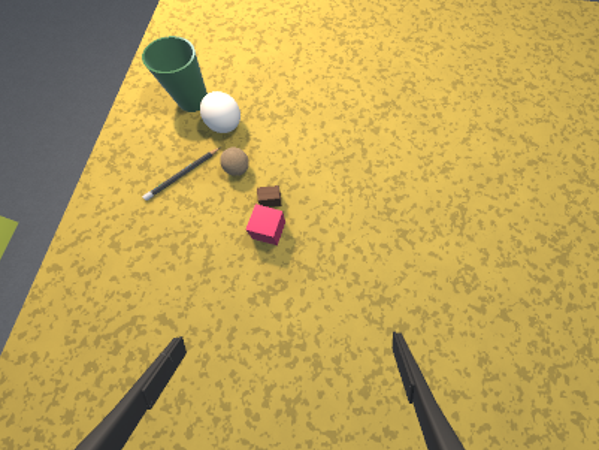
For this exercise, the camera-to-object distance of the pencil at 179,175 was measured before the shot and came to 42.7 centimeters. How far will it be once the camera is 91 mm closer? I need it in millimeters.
It works out to 336 mm.
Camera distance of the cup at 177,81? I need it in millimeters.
The camera is 415 mm from the cup at 177,81.
